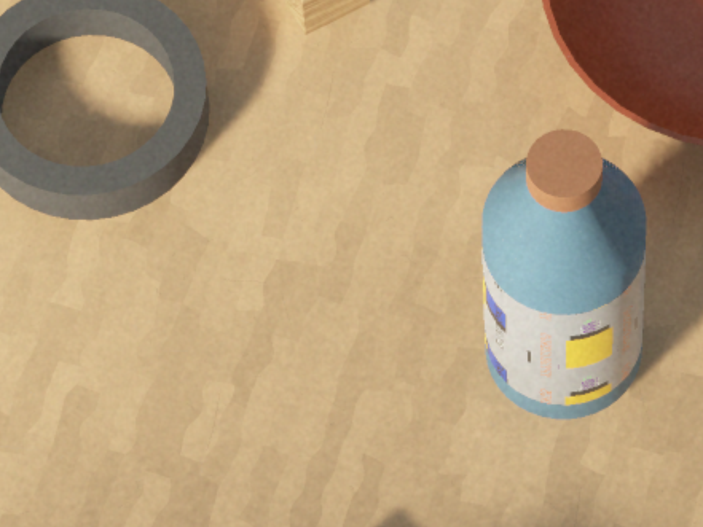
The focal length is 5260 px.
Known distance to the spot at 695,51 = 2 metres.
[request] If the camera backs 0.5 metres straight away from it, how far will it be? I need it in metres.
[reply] That comes to 2.5 metres.
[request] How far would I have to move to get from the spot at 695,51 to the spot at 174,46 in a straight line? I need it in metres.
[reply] 0.2 metres
